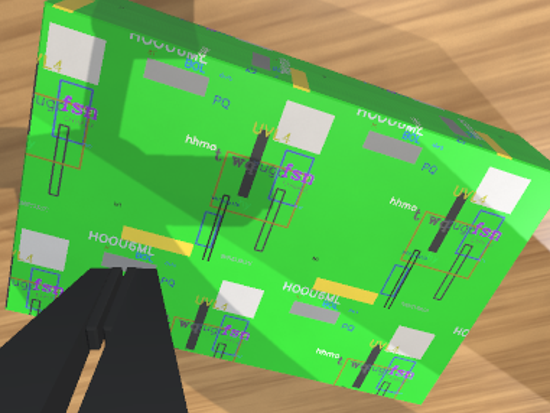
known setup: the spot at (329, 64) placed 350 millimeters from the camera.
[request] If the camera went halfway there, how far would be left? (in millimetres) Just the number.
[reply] 175
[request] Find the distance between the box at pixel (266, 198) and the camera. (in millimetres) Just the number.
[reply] 314
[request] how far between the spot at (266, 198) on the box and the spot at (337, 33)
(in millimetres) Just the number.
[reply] 120
